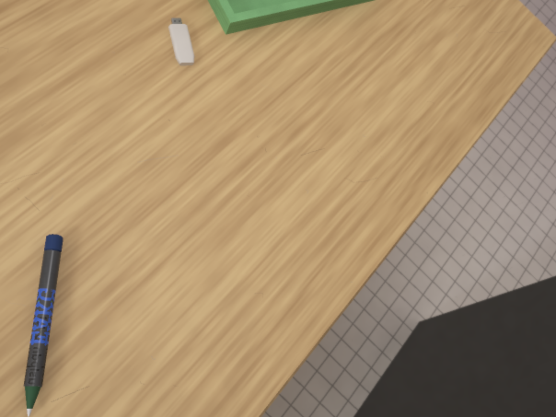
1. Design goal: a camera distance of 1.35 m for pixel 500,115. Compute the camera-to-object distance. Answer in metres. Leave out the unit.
1.502
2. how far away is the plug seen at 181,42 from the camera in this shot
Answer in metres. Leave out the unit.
0.465
